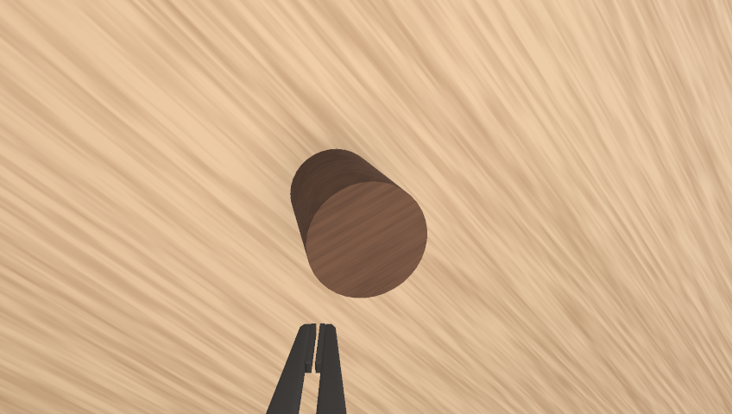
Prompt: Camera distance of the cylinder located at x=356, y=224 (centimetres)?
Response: Roughly 16.7 centimetres

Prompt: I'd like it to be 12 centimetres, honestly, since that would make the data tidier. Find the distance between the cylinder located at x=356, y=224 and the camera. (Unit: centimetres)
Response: Roughly 16.7 centimetres

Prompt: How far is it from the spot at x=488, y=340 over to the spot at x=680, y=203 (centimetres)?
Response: Roughly 18.1 centimetres

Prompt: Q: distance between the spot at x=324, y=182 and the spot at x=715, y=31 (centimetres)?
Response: Roughly 29 centimetres

